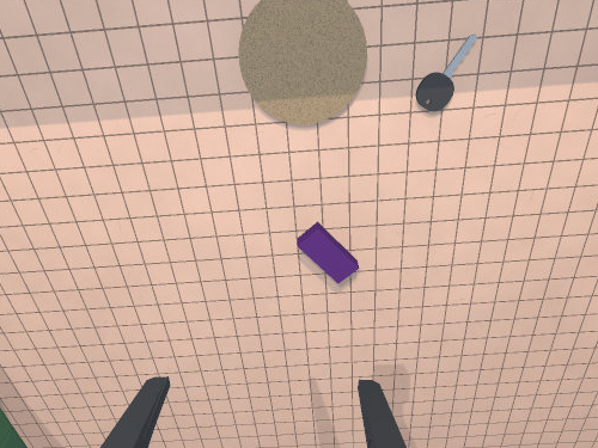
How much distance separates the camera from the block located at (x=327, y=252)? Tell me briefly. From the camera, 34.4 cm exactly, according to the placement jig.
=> It's 34.4 cm.
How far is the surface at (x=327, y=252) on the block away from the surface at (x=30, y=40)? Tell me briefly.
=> It comes to 28.1 cm.
